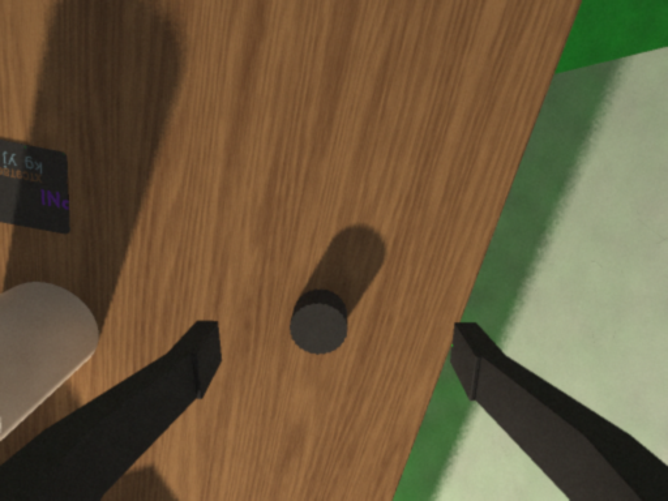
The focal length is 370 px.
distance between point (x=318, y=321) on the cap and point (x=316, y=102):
135 millimetres.
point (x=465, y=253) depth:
244 millimetres.
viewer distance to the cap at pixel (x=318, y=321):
237 millimetres.
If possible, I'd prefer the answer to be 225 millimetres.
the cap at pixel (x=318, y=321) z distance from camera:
237 millimetres.
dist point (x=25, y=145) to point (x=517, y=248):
663 millimetres.
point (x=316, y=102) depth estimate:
215 millimetres.
